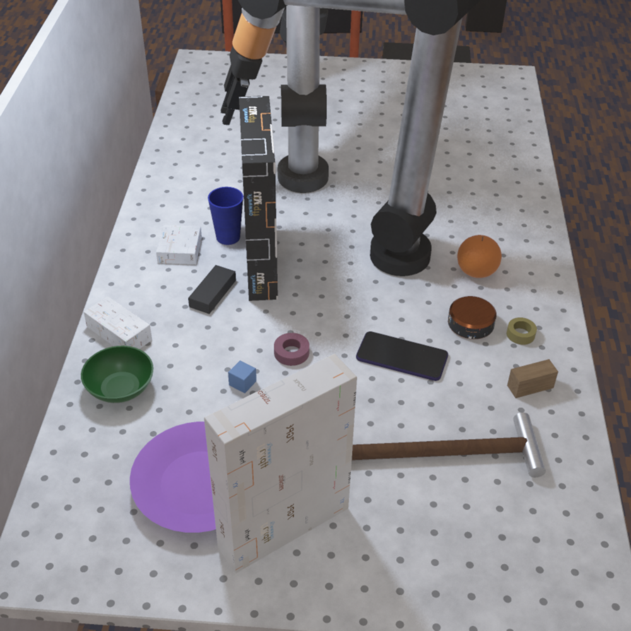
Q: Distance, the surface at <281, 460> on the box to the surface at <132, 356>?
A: 0.48 meters
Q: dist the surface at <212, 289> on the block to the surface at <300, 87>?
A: 0.45 meters
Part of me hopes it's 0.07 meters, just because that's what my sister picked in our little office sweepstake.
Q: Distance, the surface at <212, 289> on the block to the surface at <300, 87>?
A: 0.45 meters
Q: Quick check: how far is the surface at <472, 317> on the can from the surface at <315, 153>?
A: 0.53 meters
